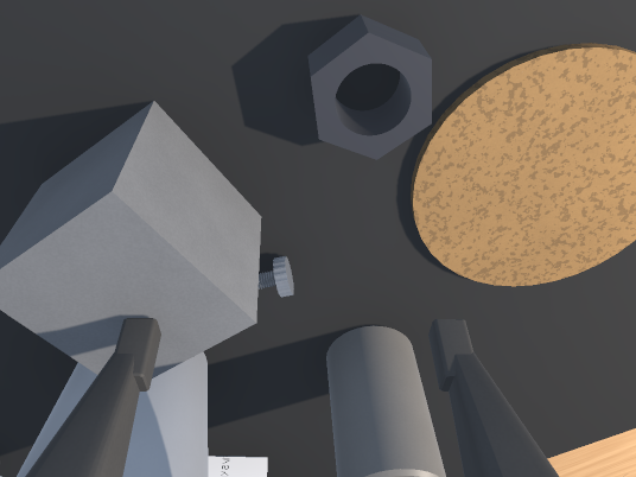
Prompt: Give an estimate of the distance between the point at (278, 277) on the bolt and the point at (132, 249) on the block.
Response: 68 mm

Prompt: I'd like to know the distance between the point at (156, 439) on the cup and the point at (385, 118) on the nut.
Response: 125 mm

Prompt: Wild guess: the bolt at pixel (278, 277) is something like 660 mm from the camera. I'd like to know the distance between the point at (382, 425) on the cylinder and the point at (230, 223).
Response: 87 mm

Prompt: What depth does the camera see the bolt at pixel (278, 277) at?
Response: 189 mm

